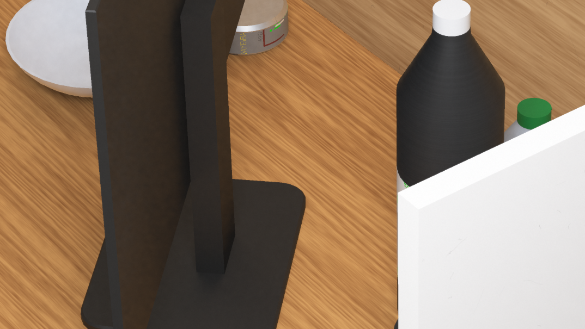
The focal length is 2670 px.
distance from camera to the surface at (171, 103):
2.2m
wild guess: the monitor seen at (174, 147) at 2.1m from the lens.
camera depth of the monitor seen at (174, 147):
2.2m
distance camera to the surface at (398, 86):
2.2m
